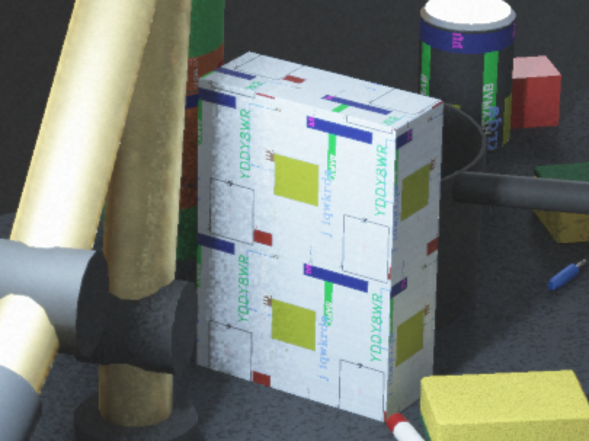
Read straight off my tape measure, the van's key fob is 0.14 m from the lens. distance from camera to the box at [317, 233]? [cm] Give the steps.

Actual size ≈ 16.2 cm
Edges: (198, 232), (436, 241)
Apparent size = √((436 − 198)² + (241 − 232)²) = 238 px
Focal length ≈ 3350 px
Distance from the camera = focal length × actual size / apparent size = 3350 × 16.2 / 238 = 228.0 cm
